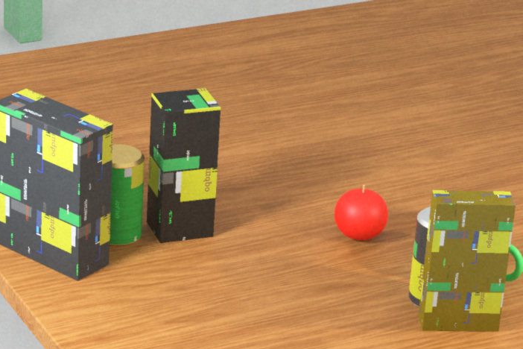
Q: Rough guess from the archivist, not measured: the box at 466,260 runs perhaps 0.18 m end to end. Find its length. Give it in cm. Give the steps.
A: Distance from the camera ≈ 251.6 cm
Edges: (458, 330), (474, 190)
Span in the image = √((474 - 458)² + (330 - 190)²) = 141 px
Focal length ≈ 2040 px
Actual span = distance from the camera · span in the image / focal length = 251.6 · 141 / 2040 = 17.4 cm
